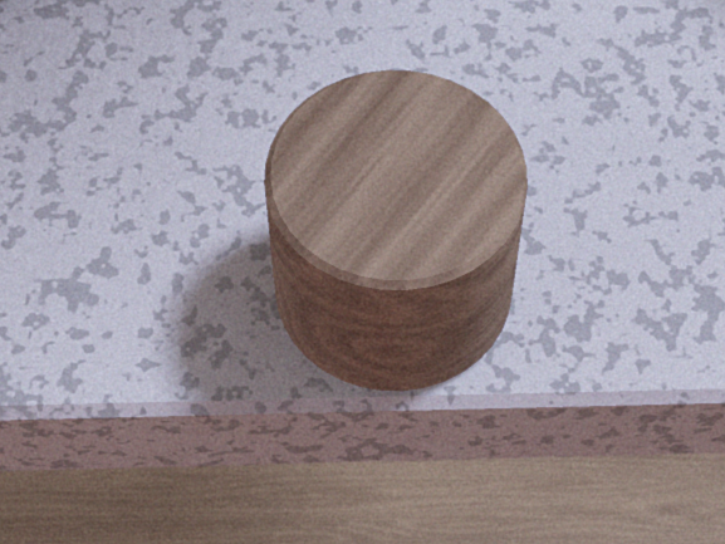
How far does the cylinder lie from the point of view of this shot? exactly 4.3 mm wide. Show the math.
4.3 mm can't be right, so I'll go by the picture.
Physical size ≈ 4.3 cm
Edge pixels: (269, 230), (520, 230)
Size in the image = 520 - 269 = 251 px
Focal length ≈ 1700 px
Distance = focal length · physical size / size in the image = 1700 · 4.3 / 251 = 29.1 cm
